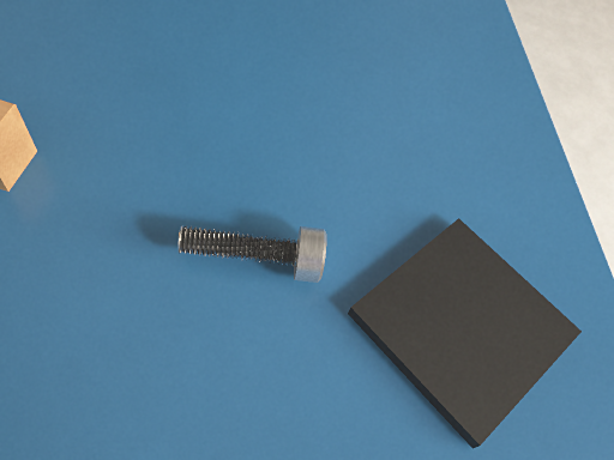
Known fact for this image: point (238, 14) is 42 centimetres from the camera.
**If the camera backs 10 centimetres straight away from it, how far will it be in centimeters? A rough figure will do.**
52 centimetres

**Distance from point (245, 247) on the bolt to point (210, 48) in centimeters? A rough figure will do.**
About 17 centimetres

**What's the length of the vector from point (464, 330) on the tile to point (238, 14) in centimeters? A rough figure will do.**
About 28 centimetres

